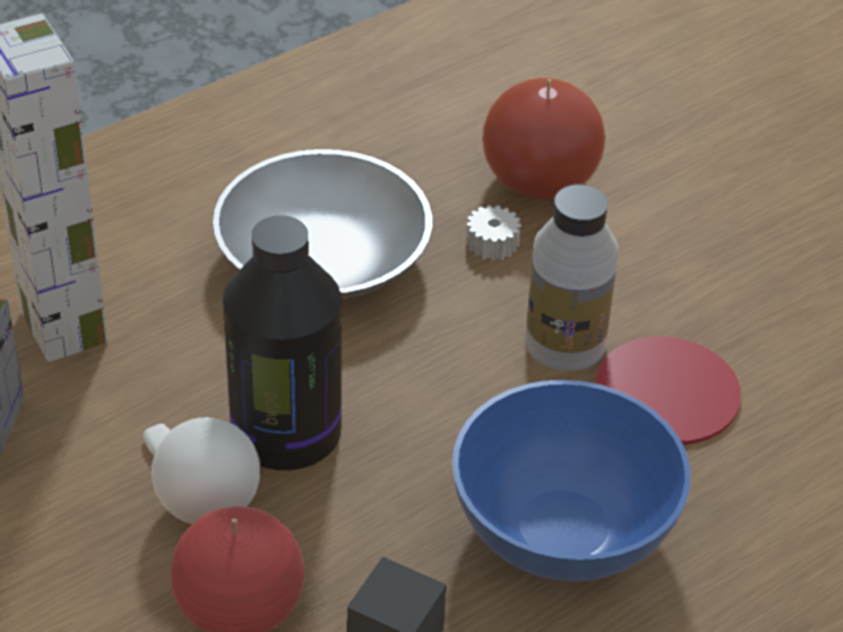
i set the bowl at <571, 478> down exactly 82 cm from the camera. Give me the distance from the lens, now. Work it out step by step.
Distance = 82.0 cm (from the question)
There's nothing to calculate: the depth is 82.0 cm.
